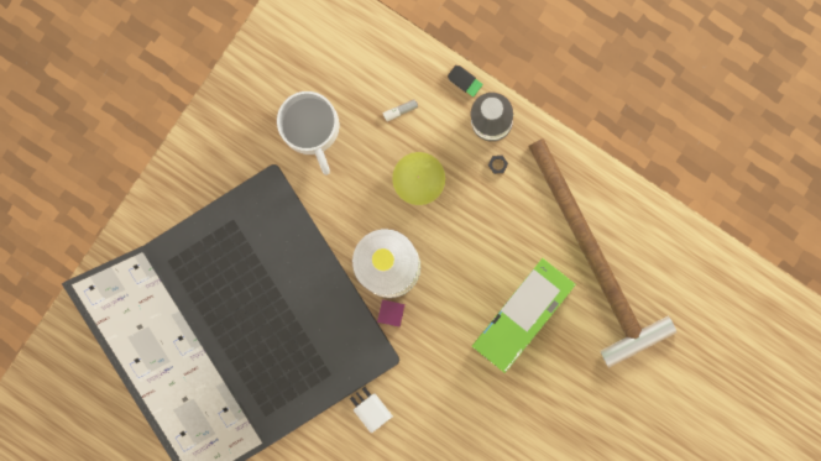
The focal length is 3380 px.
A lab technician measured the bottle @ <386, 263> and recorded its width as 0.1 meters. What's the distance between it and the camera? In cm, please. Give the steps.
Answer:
Real size = 10.0 cm (as stated)
Edge pixels: (362, 239), (411, 288)
Size in pixels = √((411 − 362)² + (288 − 239)²) = 69 px
Depth = focal length × real size / size in pixels = 3380 × 10.0 / 69 = 489.9 cm
